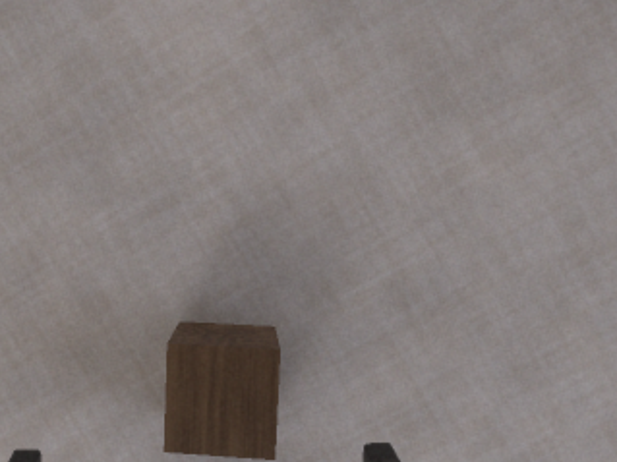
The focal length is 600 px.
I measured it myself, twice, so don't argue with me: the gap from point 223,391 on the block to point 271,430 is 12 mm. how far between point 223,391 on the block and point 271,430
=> 12 mm
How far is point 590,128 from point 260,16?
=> 74 mm
